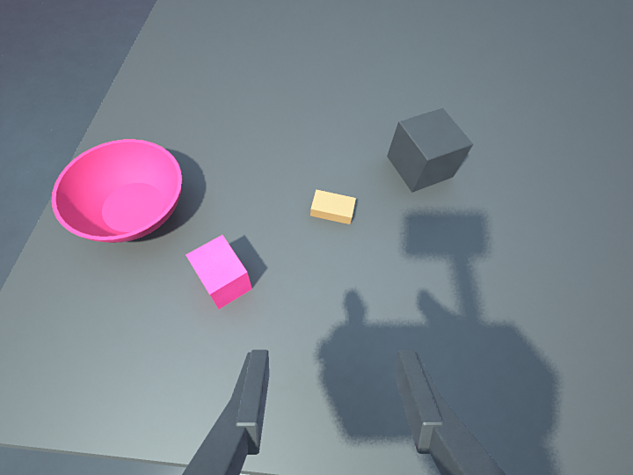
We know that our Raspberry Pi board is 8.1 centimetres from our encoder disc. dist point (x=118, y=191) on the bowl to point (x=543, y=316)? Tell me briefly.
Approximately 38.6 centimetres.

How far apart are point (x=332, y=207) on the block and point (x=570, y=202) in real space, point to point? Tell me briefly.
About 23.8 centimetres.

